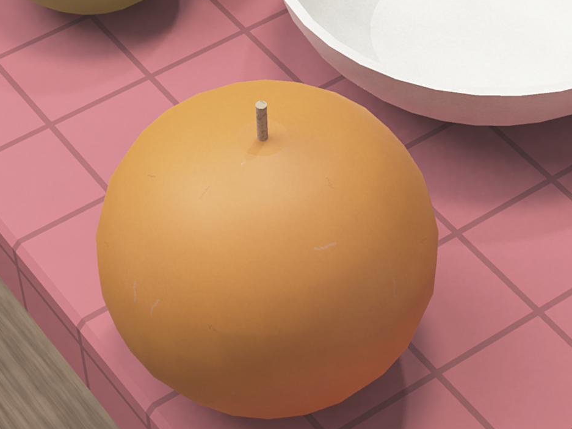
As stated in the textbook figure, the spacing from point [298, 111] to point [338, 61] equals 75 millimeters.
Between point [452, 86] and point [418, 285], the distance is 75 millimeters.
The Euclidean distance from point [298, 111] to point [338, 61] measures 75 millimeters.
